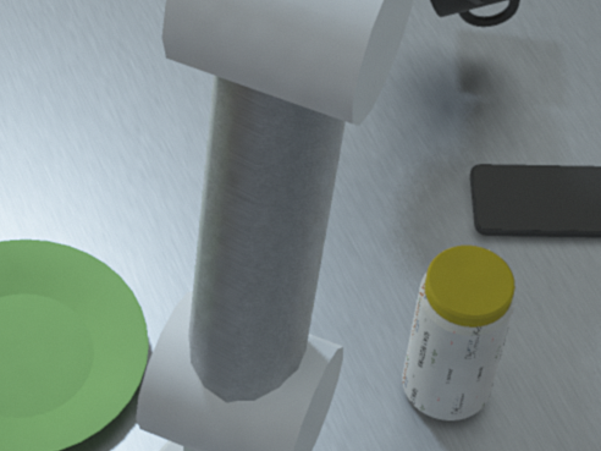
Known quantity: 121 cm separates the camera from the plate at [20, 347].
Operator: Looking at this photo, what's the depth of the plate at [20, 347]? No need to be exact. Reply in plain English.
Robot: According to the information above, 121 cm.
